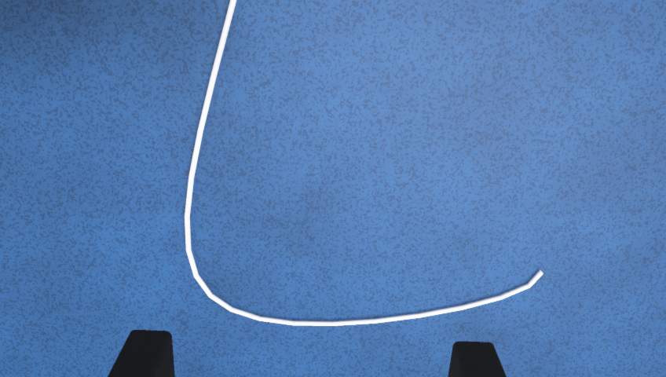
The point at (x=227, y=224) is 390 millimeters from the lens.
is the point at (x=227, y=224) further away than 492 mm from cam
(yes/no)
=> No
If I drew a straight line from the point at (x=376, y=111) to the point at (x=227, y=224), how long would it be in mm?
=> 127 mm
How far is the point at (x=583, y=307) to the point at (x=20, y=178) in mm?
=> 402 mm
